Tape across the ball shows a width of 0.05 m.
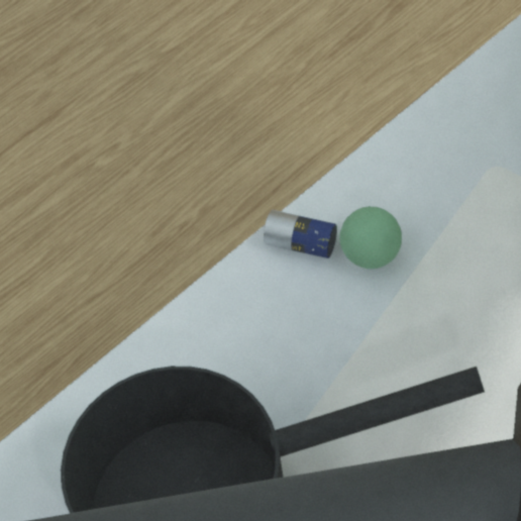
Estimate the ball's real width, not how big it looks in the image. 0.05 m
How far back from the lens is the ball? around 1.09 m
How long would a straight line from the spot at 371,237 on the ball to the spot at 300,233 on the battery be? around 0.06 m
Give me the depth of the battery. around 1.12 m
